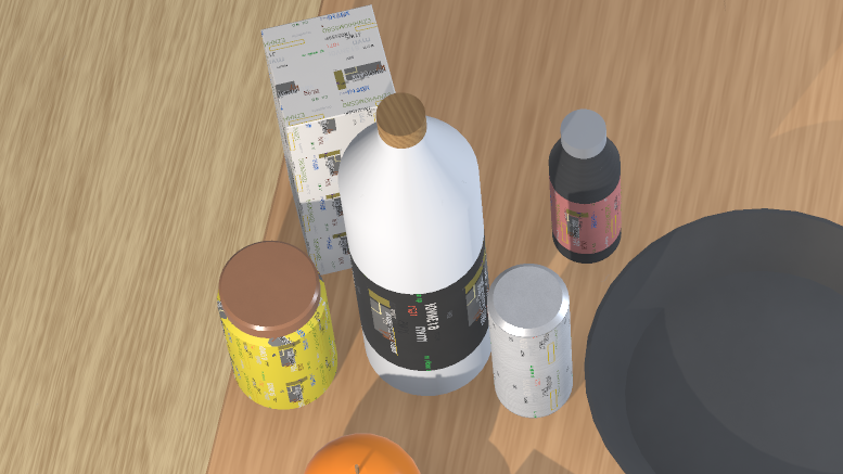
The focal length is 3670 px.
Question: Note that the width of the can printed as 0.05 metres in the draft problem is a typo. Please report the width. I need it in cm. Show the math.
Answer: Depth ≈ 238.3 cm
Edge pixels: (490, 342), (569, 338)
Size in the image = sqrt((569 - 490)^2 + (342 - 338)^2) = 79 px
Real size = depth * size in the image / focal length = 238.3 * 79 / 3670 = 5.1 cm
